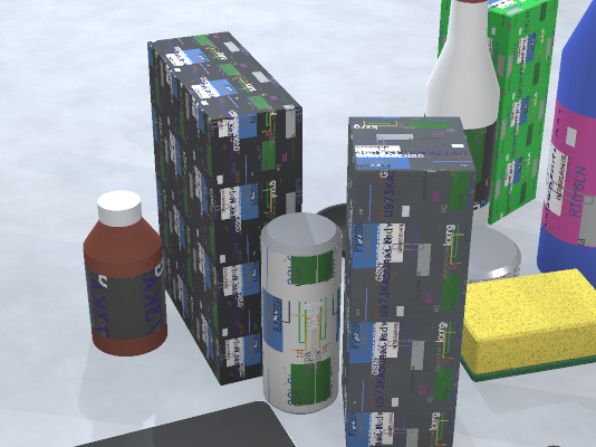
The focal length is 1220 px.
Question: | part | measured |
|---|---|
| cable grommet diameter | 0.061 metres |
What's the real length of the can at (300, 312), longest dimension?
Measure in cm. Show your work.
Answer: Depth ≈ 81.9 cm
Opposite edges: (301, 212), (301, 414)
Apparent span = 414 - 212 = 202 px
Real span = depth · apparent span / focal length = 81.9 · 202 / 1220 = 13.6 cm
